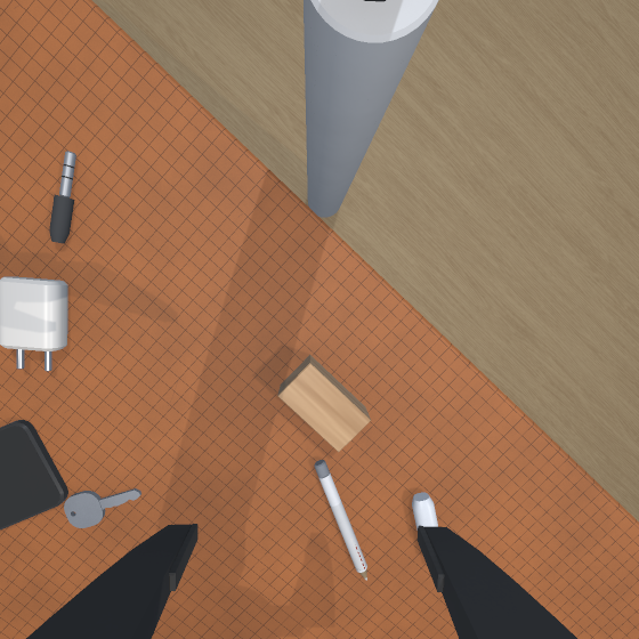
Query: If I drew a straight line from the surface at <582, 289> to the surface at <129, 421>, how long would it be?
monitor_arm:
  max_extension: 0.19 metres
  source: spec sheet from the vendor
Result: 1.192 metres.
